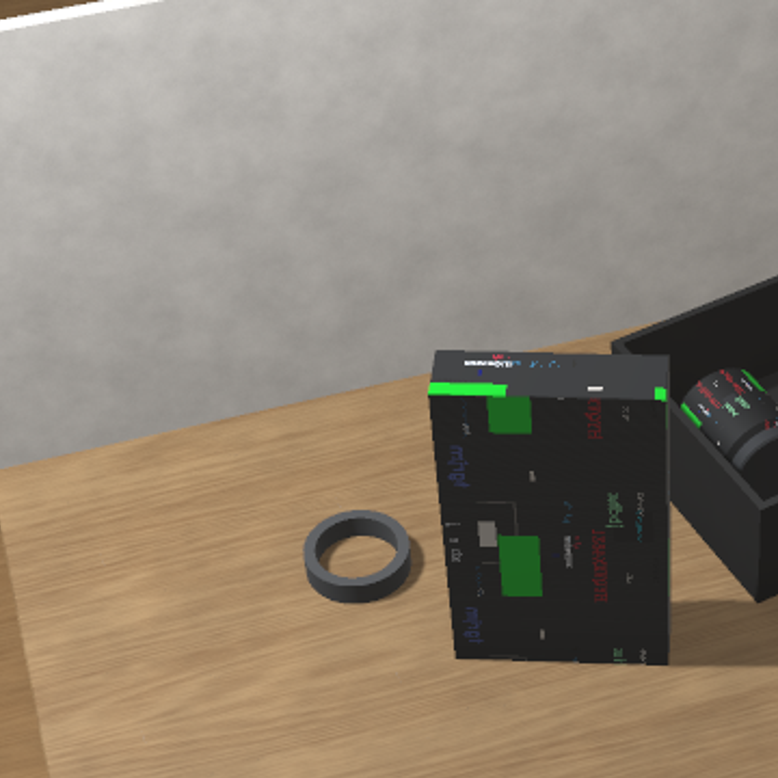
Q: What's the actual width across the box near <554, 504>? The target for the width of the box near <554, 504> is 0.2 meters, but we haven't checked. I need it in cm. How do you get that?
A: Distance from the camera ≈ 199.9 cm
Endpoints: (440, 508), (669, 506)
Size in the image = √((669 − 440)² + (508 − 506)²) = 229 px
Focal length ≈ 2420 px
Actual size = distance from the camera × size in the image / focal length = 199.9 × 229 / 2420 = 18.9 cm
